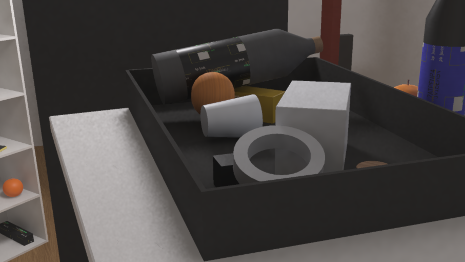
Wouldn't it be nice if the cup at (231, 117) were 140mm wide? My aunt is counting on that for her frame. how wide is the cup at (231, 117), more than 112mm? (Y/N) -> N
